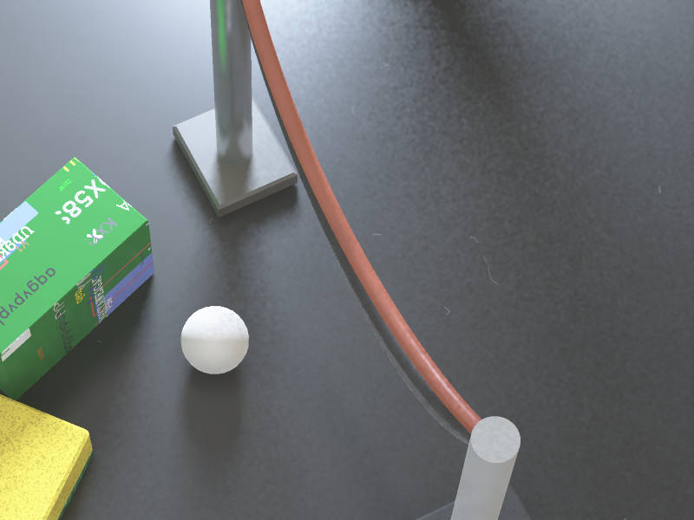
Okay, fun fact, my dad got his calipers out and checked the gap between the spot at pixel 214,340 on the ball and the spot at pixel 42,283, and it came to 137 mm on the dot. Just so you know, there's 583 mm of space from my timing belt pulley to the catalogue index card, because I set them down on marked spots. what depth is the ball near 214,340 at 1622 mm
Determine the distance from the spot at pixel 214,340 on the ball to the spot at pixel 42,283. 137 mm
